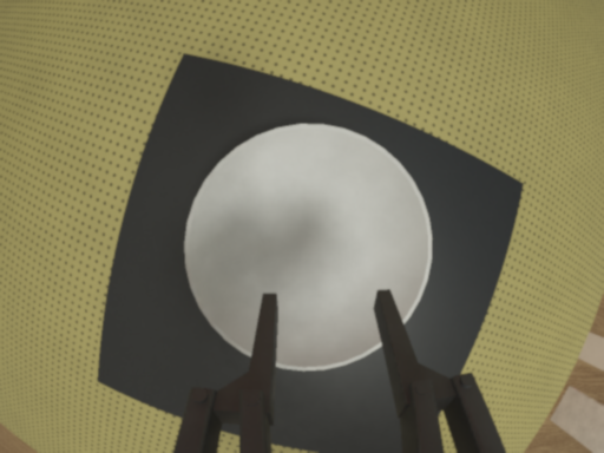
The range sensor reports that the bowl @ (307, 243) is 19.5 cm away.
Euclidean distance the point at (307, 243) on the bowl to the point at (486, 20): 25.7 cm
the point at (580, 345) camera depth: 22.6 cm
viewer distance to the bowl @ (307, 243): 19.5 cm
